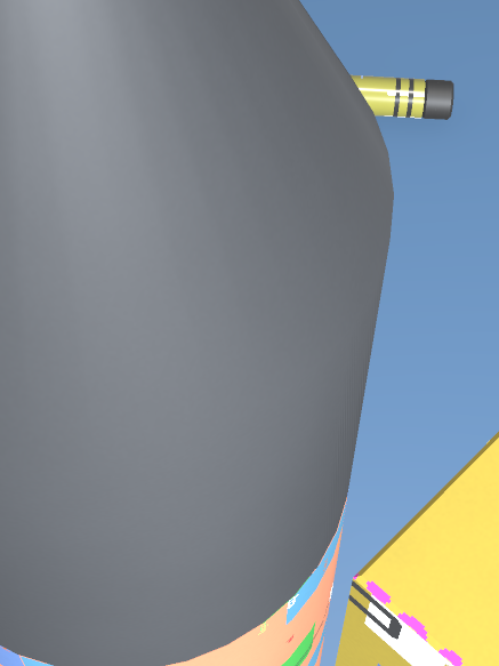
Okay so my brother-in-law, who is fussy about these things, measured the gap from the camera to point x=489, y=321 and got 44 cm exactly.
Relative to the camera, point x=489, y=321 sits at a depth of 44 cm.
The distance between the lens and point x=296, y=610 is 23 cm.
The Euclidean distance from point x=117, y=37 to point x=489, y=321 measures 33 cm.
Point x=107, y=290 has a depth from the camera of 13 cm.
